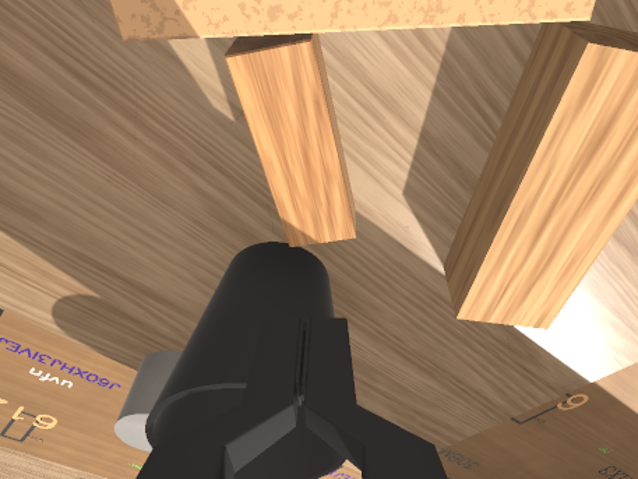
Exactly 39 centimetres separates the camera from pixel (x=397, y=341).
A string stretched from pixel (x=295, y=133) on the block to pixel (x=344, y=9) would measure 11 centimetres.
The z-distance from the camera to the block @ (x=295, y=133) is 24 centimetres.
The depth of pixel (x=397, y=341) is 39 centimetres.
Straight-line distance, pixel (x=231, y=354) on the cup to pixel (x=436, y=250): 17 centimetres.
